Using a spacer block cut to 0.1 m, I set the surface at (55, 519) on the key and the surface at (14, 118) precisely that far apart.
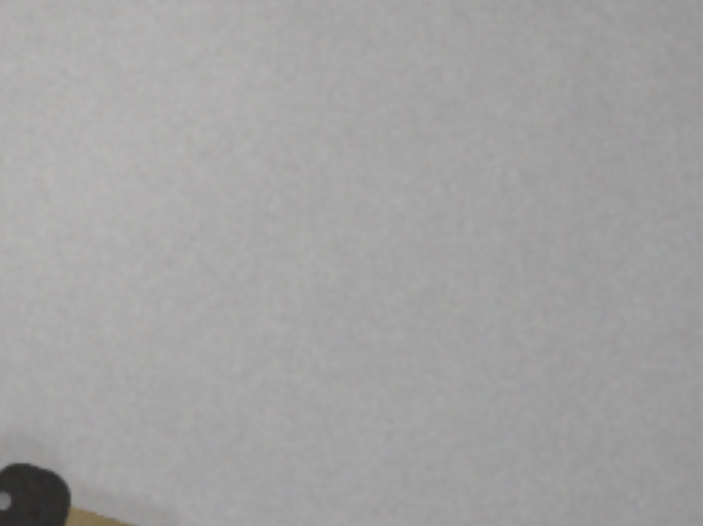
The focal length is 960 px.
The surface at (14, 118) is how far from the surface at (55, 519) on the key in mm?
100 mm.
